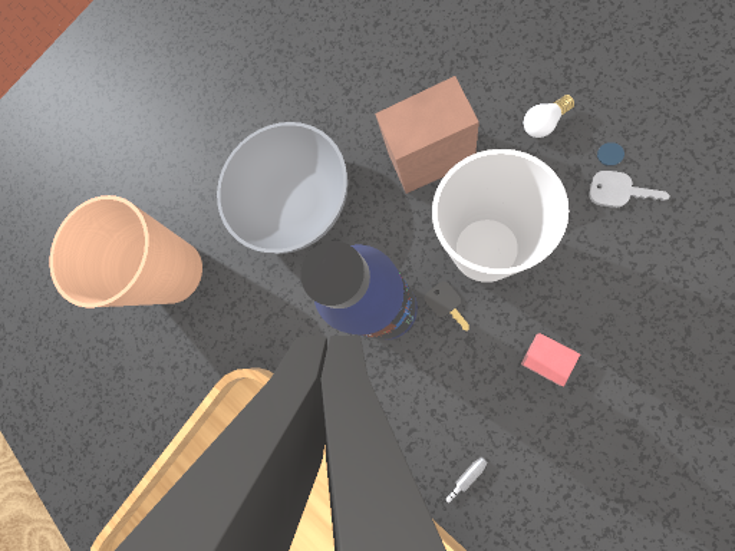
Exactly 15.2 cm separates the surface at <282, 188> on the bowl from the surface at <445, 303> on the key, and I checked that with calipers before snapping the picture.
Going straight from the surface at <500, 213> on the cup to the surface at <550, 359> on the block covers 9.7 cm.
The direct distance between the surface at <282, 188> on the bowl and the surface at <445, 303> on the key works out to 15.2 cm.
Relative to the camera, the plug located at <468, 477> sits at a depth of 25.3 cm.
